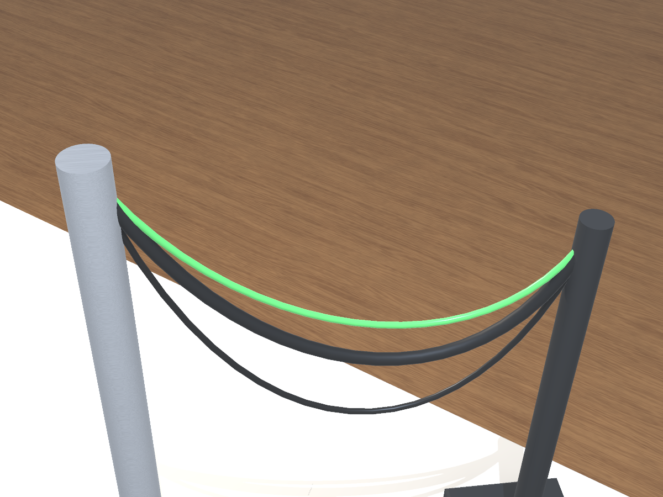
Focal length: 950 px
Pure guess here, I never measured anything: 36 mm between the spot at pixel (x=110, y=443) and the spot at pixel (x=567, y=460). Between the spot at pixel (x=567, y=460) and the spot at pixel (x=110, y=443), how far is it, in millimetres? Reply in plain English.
Straight-line distance, the spot at pixel (x=110, y=443) to the spot at pixel (x=567, y=460): 1412 mm.
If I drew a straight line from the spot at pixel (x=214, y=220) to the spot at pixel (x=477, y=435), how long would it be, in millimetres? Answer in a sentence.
Measured in 3D, the distance from the spot at pixel (x=214, y=220) to the spot at pixel (x=477, y=435) is 1675 mm.
